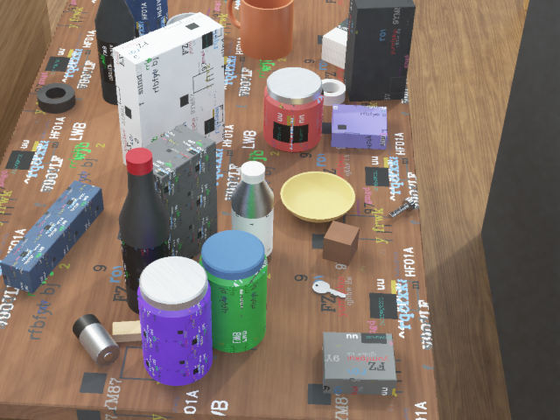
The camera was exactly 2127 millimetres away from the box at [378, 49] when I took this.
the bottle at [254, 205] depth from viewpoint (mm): 1707
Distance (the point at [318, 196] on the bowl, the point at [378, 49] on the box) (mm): 383
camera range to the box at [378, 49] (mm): 2127
